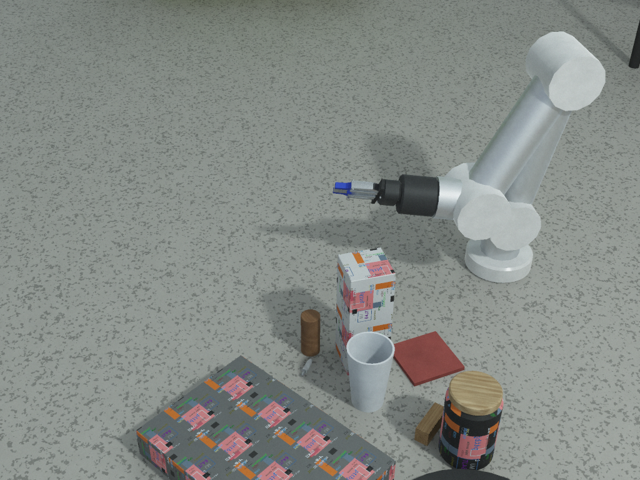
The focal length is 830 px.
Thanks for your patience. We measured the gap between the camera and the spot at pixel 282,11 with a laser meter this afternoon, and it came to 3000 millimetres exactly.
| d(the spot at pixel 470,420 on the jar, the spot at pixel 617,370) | 419 millimetres. |
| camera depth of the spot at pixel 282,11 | 3000 millimetres. |
